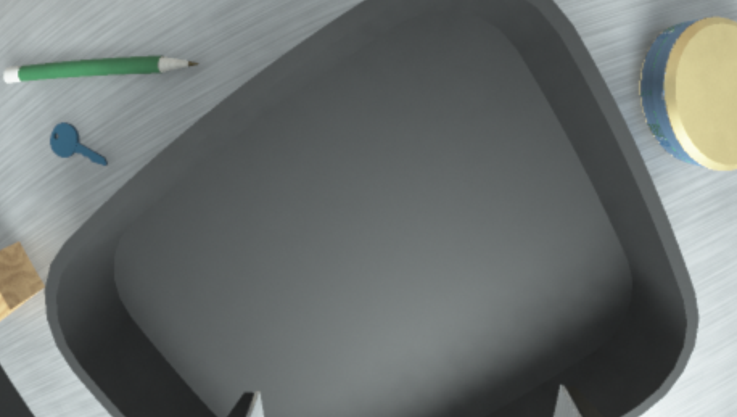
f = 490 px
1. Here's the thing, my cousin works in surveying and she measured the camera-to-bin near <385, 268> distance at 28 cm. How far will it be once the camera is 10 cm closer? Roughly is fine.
That comes to 18 cm.
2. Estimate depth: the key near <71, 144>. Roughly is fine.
That's 27 cm.
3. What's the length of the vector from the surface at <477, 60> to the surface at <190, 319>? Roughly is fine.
I get 23 cm.
